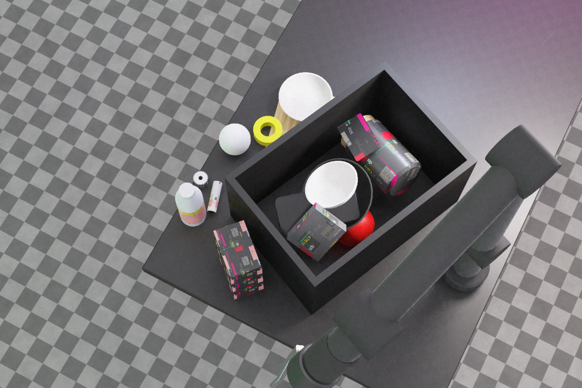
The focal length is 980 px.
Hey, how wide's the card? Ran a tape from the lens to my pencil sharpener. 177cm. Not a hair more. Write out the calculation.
Distance ≈ 185.0 cm
Edges: (346, 144), (371, 129)
Size in the image = √((371 − 346)² + (144 − 129)²) = 29 px
Real size = distance × size in the image / focal length = 185.0 × 29 / 980 = 5.5 cm
